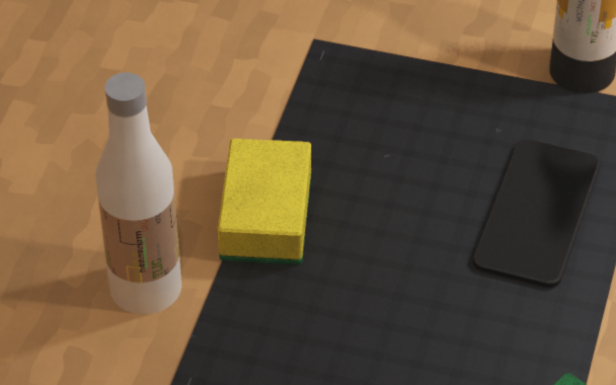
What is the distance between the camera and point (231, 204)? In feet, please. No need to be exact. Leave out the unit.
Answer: 6
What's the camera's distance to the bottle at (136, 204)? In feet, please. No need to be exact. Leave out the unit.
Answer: 5
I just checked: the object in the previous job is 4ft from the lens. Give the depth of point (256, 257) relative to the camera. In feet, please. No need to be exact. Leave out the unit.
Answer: 6
